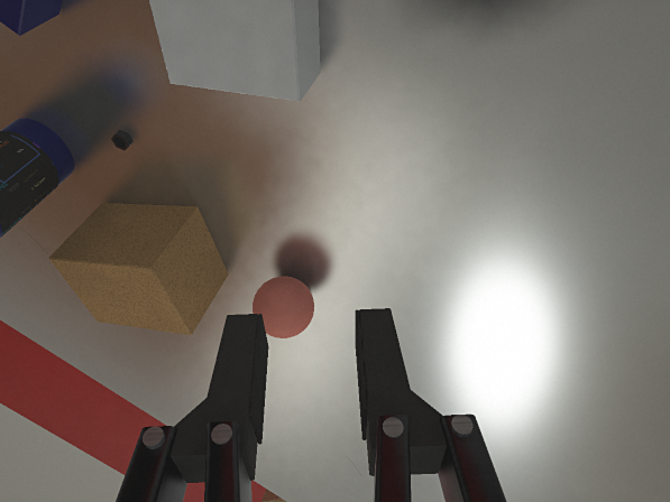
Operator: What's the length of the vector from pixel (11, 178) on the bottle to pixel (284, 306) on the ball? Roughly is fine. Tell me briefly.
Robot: About 0.17 m apart.
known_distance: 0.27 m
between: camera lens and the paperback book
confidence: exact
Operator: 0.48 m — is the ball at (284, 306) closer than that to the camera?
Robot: Yes
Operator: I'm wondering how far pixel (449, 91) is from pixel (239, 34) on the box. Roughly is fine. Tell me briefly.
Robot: roughly 0.09 m
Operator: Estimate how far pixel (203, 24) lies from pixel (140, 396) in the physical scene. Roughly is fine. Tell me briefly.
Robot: About 0.47 m apart.
